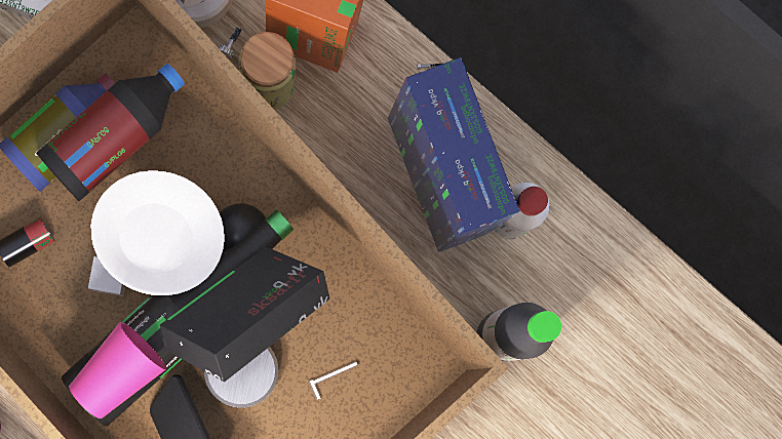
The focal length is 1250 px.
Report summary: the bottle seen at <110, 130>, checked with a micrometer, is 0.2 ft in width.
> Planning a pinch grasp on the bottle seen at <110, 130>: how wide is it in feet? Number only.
0.2
